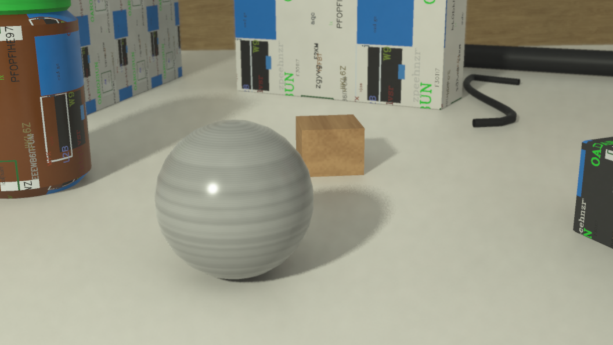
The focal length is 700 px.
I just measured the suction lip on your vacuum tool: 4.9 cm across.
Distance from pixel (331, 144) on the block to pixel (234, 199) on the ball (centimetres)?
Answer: I get 15.5 cm.
